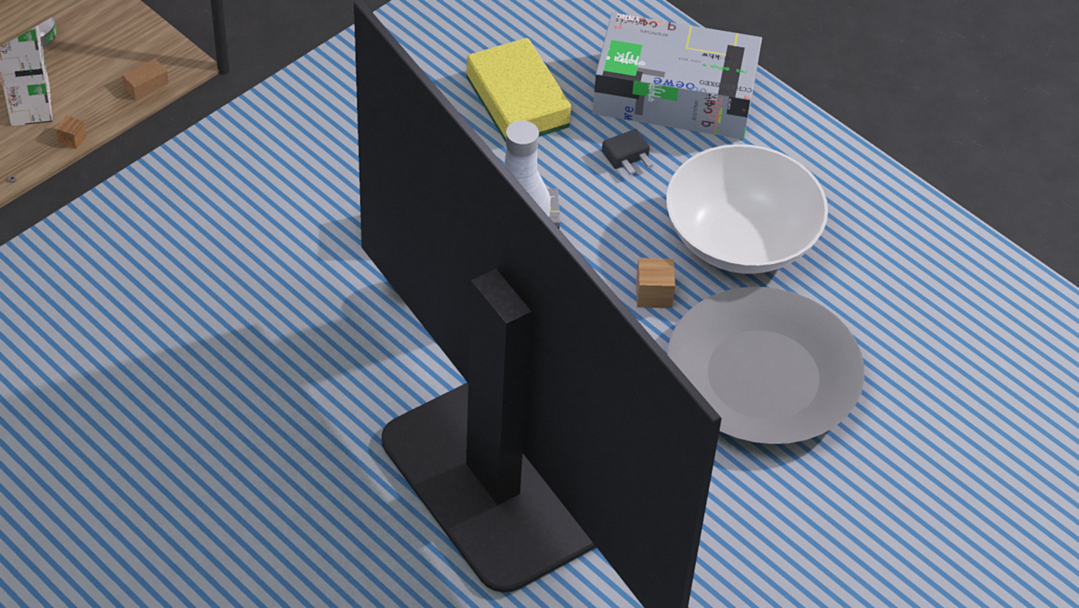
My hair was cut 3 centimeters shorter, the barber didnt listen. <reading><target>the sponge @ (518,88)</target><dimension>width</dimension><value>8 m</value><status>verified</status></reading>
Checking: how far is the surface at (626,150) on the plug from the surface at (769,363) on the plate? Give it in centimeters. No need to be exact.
approx 30 centimeters
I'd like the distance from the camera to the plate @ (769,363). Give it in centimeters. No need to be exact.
It's roughly 218 centimeters from the lens.
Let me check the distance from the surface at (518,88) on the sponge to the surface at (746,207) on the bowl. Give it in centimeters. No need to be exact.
They're about 28 centimeters apart.
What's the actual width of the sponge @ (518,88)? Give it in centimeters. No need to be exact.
8 m can't be right. It looks like about 8 centimeters.
